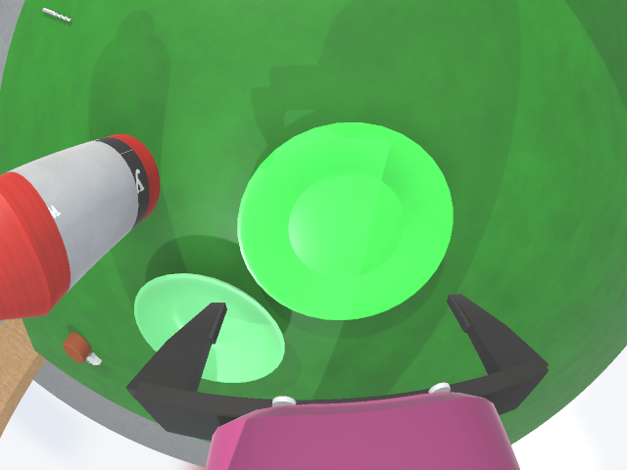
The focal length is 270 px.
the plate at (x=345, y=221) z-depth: 6.9 in
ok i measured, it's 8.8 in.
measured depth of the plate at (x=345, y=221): 8.8 in
